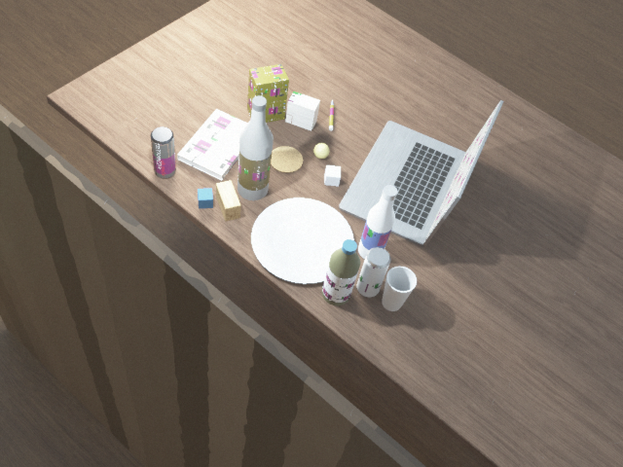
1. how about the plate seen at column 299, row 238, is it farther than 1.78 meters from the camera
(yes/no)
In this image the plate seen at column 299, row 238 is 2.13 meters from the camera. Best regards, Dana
yes
